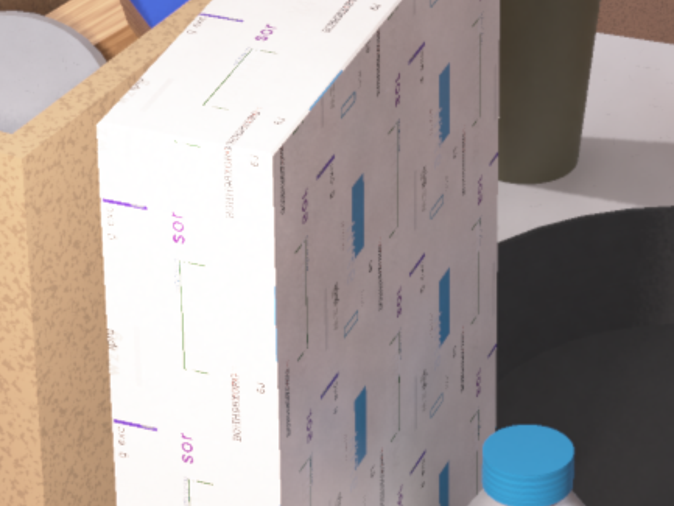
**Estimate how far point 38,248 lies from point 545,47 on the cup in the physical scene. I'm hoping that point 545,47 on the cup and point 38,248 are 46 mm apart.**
415 mm

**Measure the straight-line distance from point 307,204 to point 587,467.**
396 mm

